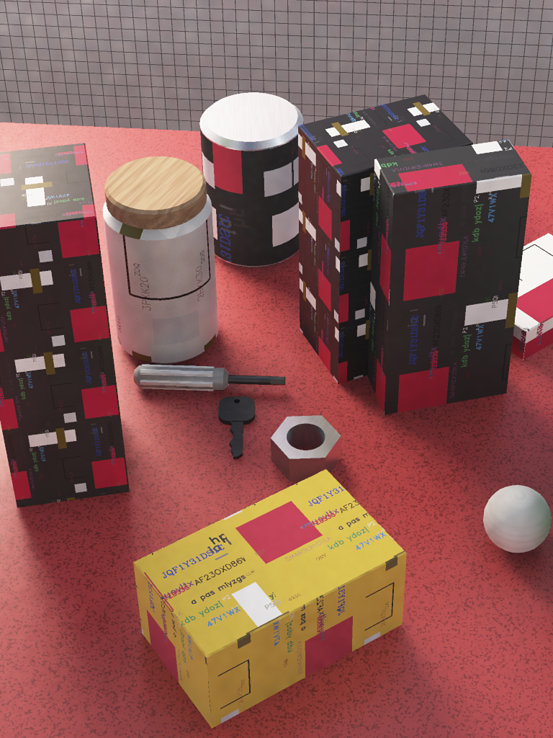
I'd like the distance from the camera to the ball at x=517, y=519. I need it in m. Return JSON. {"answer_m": 0.844}
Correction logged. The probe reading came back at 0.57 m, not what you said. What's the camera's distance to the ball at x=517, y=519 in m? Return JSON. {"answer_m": 0.57}
